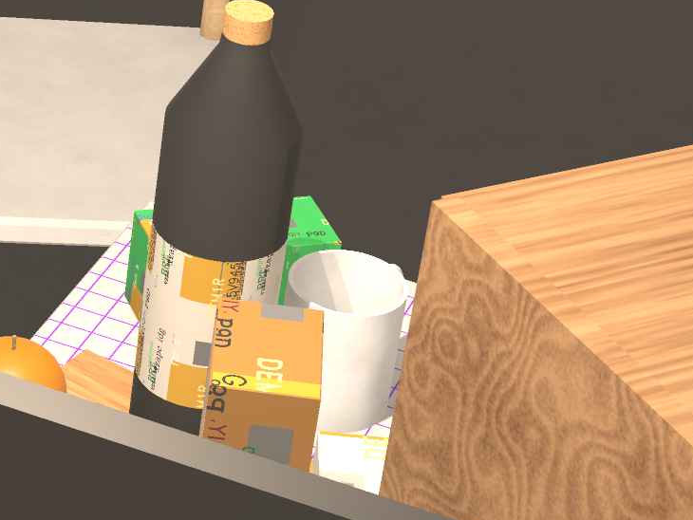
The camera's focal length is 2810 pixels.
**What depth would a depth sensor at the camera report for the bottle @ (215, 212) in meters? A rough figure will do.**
Around 1.8m.

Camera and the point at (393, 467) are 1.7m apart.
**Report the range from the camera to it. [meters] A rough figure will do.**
1.7m.

